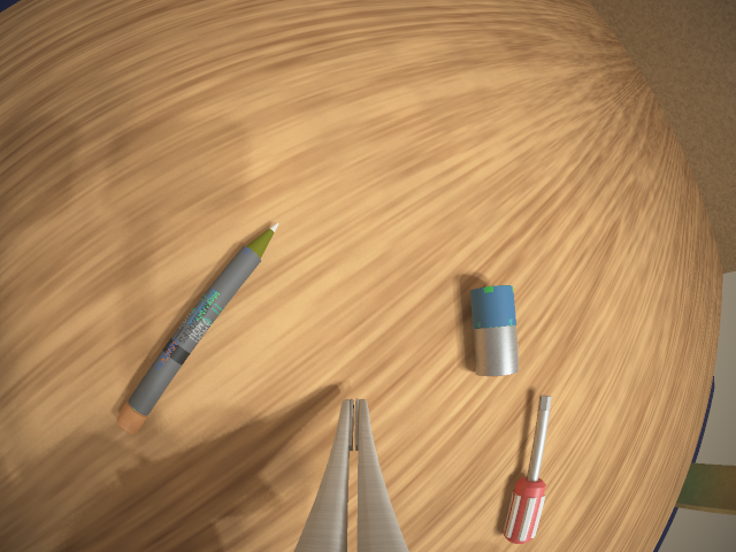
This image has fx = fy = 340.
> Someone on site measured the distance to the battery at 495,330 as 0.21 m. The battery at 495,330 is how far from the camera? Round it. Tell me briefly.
0.21 m.
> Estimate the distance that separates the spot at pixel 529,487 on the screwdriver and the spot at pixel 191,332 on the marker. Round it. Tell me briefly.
It comes to 0.26 m.
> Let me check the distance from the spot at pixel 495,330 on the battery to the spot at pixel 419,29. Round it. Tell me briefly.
0.3 m
